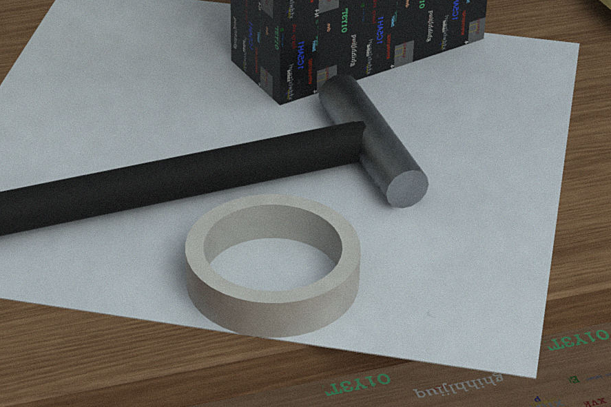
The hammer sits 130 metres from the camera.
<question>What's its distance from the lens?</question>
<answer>That 130 metres doesn't fit this picture. I'd estimate 0.98 metres.</answer>
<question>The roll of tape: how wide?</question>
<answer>0.09 metres.</answer>
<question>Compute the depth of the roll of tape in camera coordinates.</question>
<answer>0.88 metres.</answer>
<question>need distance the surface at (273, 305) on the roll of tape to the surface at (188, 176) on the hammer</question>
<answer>0.13 metres.</answer>
